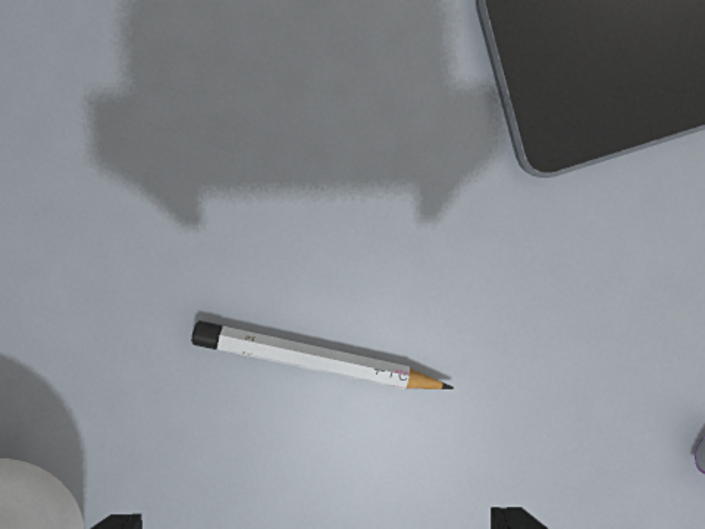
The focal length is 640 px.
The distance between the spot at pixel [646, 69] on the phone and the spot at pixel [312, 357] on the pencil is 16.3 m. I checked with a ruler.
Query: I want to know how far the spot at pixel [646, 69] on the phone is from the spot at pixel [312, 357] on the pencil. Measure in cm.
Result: I think there's been a mix-up: it looks like 16.3 cm, not 16.3 m.
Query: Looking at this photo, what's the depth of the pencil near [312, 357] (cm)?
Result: 24.8 cm
